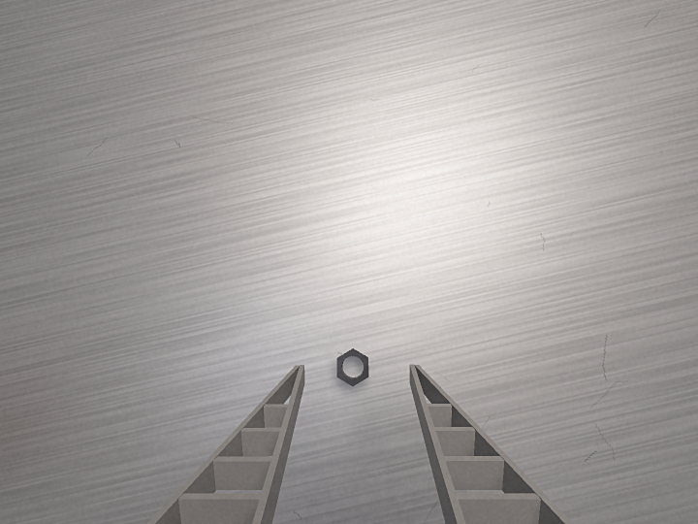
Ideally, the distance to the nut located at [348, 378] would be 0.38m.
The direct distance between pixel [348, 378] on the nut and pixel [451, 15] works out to 0.178m.
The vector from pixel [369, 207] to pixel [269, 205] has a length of 0.045m.
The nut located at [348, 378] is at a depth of 0.163m.
